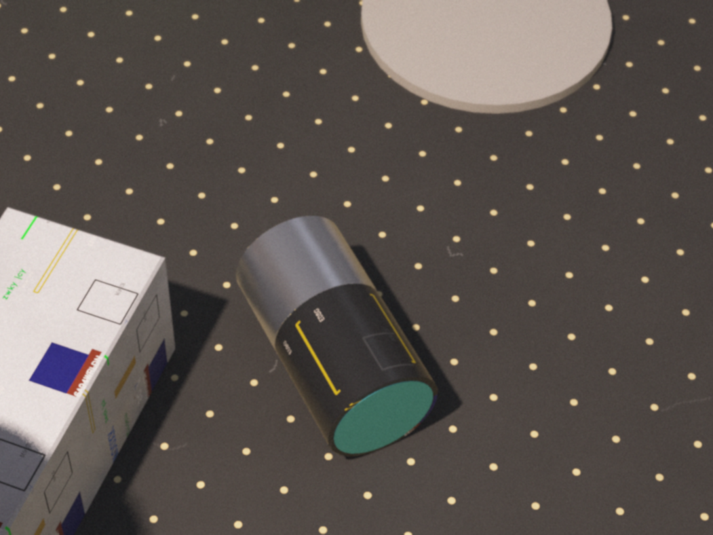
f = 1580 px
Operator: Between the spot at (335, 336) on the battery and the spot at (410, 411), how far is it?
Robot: 30 millimetres
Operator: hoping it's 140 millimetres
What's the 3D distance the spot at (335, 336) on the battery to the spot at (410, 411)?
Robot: 30 millimetres
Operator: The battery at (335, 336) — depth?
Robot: 419 millimetres
